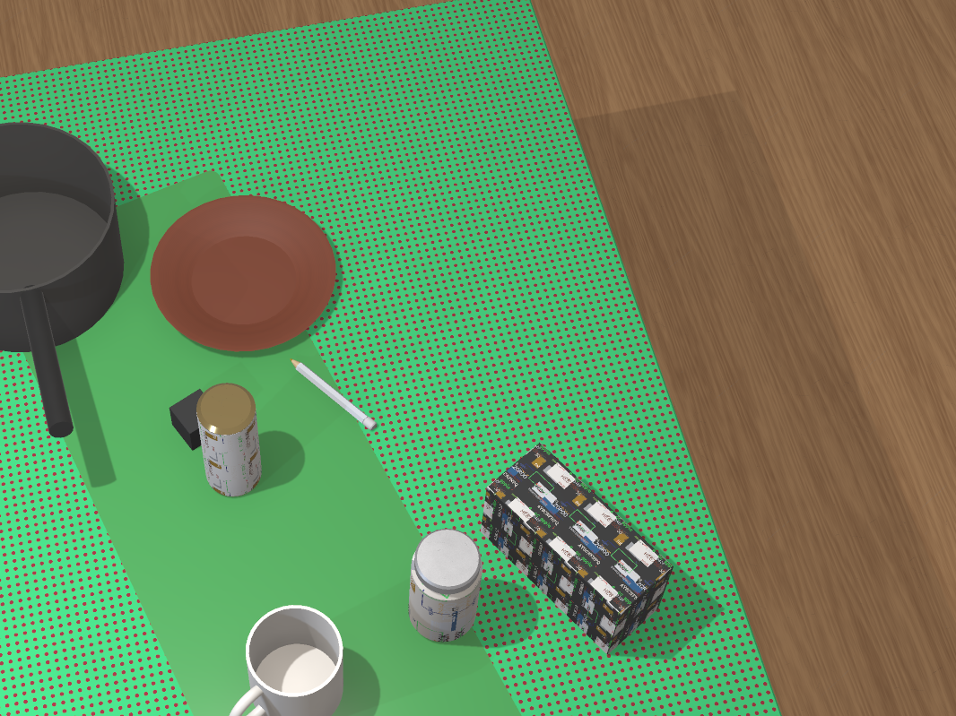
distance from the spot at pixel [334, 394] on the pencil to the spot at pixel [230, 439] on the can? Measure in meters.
about 0.18 metres
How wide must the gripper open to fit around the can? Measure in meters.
about 0.05 metres
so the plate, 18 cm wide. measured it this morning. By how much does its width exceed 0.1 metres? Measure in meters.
0.08 metres
